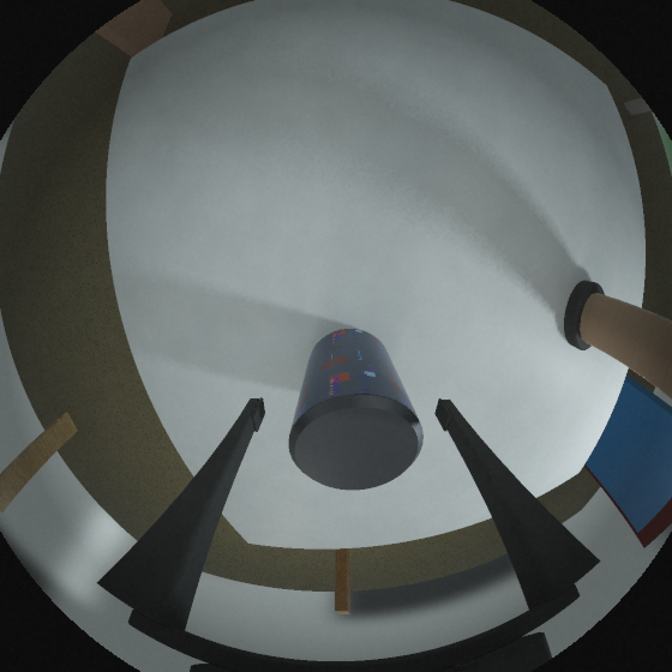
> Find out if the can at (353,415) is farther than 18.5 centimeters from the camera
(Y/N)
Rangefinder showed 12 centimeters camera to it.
N
